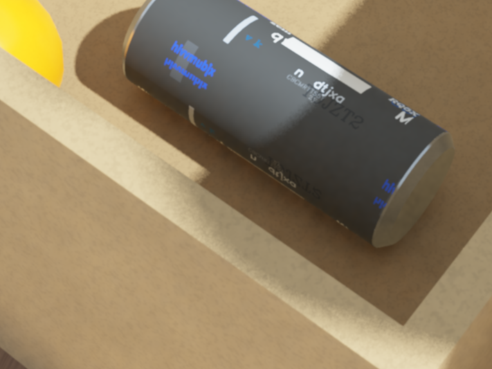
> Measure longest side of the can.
approximately 13.9 centimeters
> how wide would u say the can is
approximately 5.2 centimeters
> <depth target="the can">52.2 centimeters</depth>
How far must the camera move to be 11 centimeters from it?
41.2 centimeters
